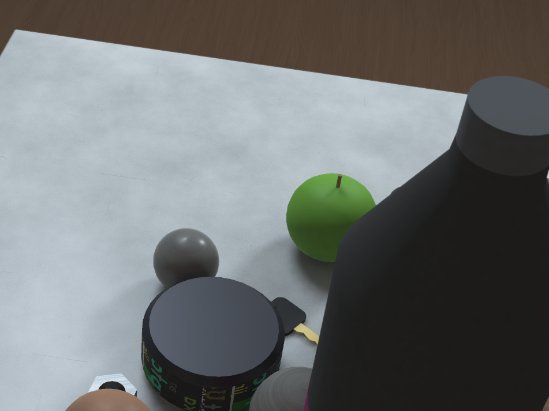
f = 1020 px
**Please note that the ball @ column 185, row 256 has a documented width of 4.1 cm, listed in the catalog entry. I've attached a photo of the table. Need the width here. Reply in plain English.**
4.1 cm wide.

